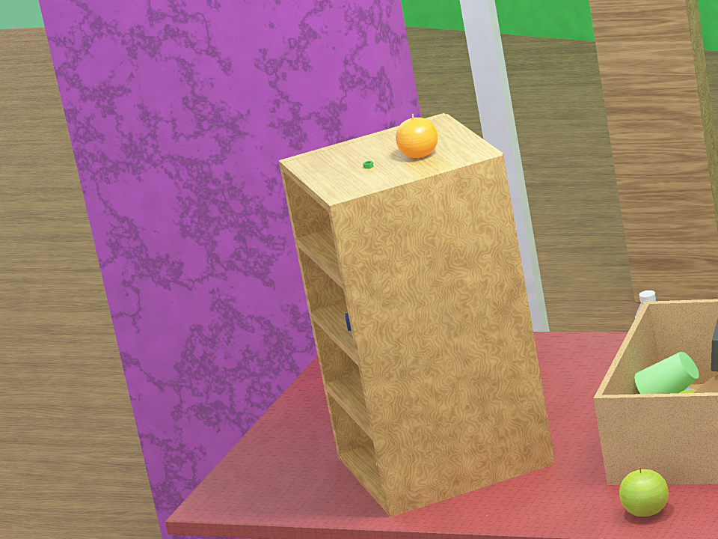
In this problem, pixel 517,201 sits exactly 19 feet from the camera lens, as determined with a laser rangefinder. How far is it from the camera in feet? 19
